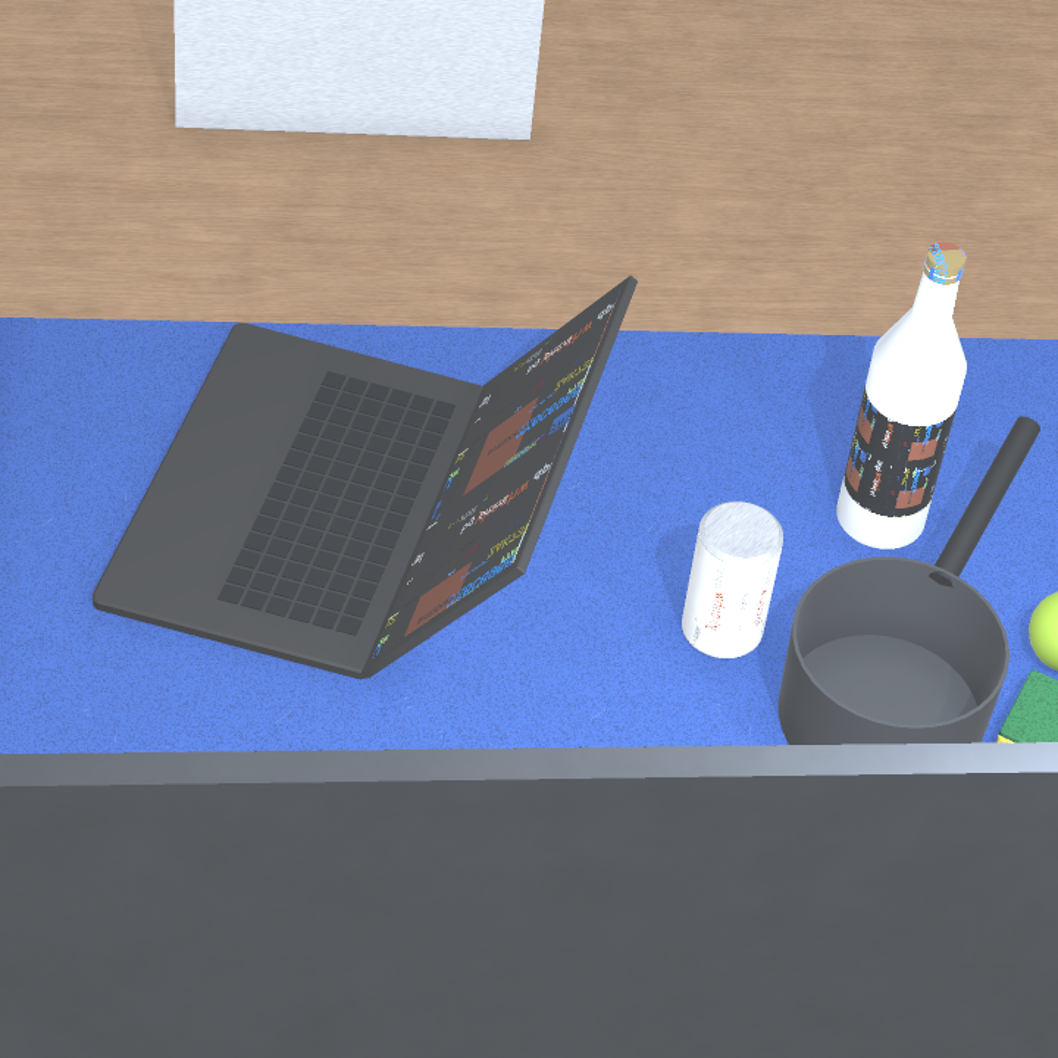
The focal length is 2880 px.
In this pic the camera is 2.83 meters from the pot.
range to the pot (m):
2.83
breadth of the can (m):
0.08
